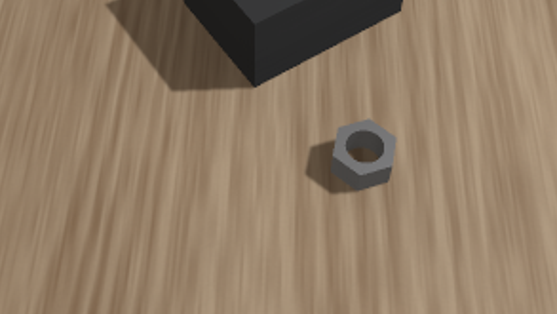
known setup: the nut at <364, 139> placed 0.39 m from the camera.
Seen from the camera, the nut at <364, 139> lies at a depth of 0.39 m.
